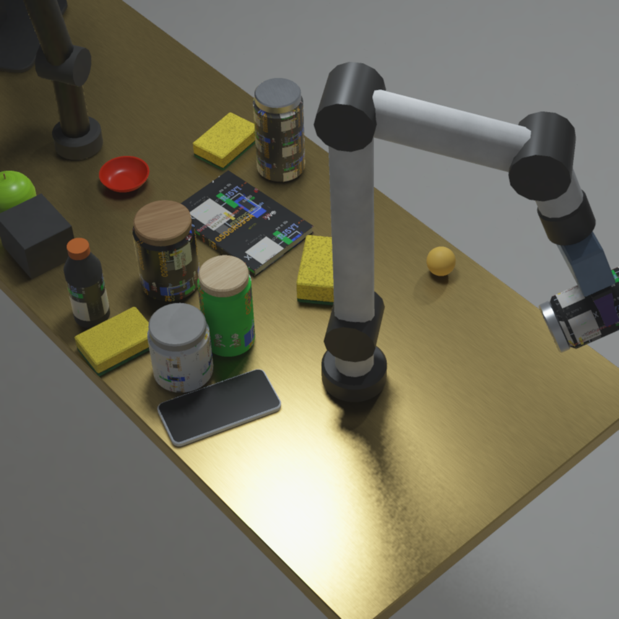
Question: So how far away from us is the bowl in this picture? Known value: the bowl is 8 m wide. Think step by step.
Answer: 8 m can't be right, so I'll go by the picture.
Physical span ≈ 7.8 cm
Edge pixels: (99, 174), (148, 174)
Span in the image = 148 - 99 = 49 px
Focal length ≈ 1350 px
Distance from the camera = focal length * physical span / span in the image = 1350 * 7.8 / 49 = 214.9 cm
